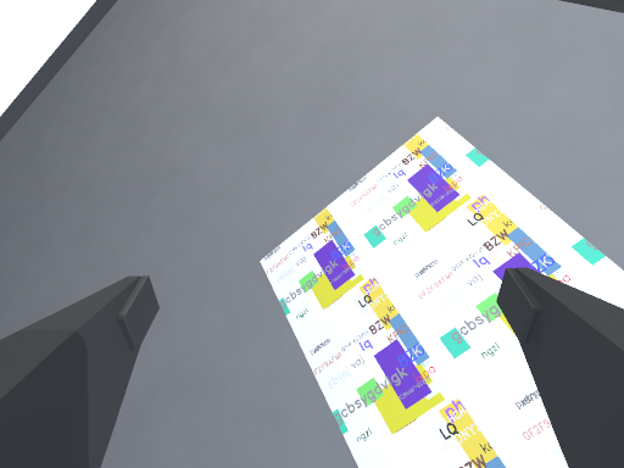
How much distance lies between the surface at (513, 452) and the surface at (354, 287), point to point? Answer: 14.9 centimetres
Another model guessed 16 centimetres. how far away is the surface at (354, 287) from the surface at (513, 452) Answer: 14.9 centimetres
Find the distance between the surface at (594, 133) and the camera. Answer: 27 centimetres
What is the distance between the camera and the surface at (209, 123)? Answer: 50.4 centimetres
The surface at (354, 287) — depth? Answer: 31.4 centimetres
